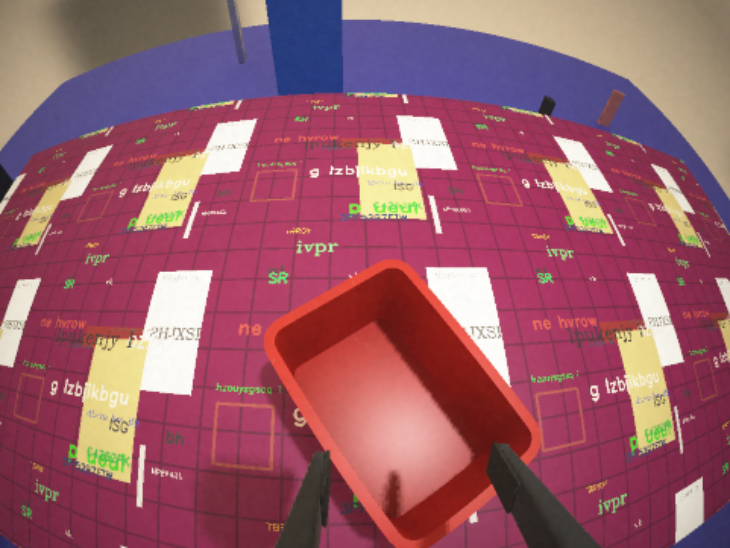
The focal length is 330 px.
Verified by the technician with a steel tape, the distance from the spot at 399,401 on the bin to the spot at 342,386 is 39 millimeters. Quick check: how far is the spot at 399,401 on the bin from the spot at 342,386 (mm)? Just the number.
39
